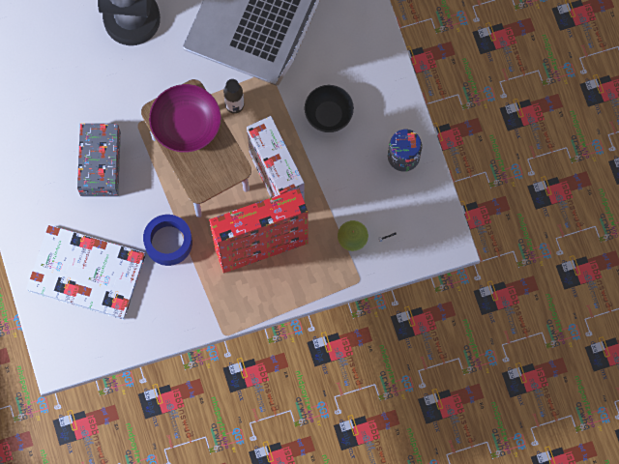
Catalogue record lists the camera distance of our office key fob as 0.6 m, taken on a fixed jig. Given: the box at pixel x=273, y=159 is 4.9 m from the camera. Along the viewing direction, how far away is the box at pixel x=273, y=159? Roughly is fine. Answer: 4.9 m
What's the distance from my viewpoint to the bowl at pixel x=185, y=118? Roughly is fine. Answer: Roughly 5 m
